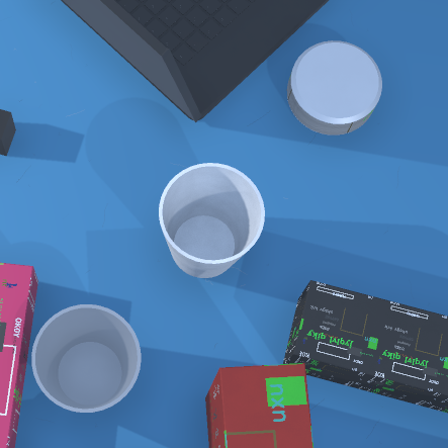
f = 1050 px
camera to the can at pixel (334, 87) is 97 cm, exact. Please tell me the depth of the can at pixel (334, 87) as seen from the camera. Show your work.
Depth = 97.0 cm (your figure)
So the depth is 97.0 cm.
